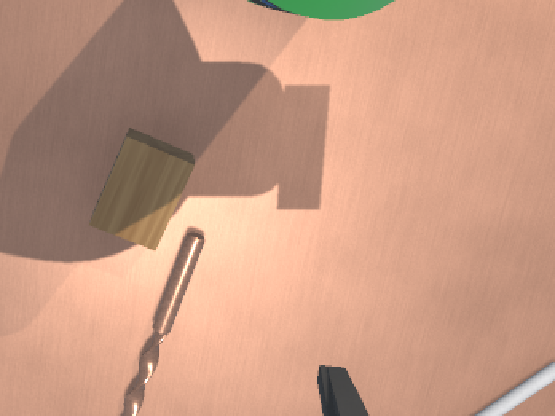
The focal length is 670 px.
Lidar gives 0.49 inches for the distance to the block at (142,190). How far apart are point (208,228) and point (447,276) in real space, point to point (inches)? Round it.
Approx. 4 inches.
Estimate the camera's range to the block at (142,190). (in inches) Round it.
That 0.49 inches doesn't fit this picture. I'd estimate 9 inches.
